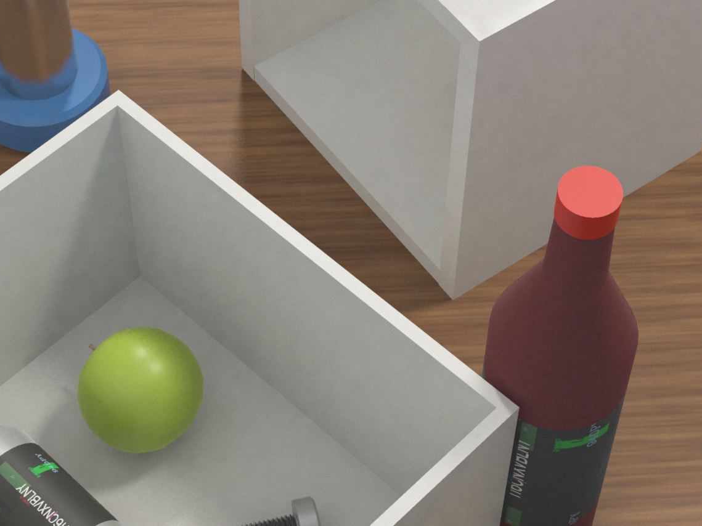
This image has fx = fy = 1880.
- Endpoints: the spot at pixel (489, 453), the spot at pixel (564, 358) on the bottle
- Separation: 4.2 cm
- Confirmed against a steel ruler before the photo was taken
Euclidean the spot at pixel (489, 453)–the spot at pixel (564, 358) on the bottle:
4.2 cm
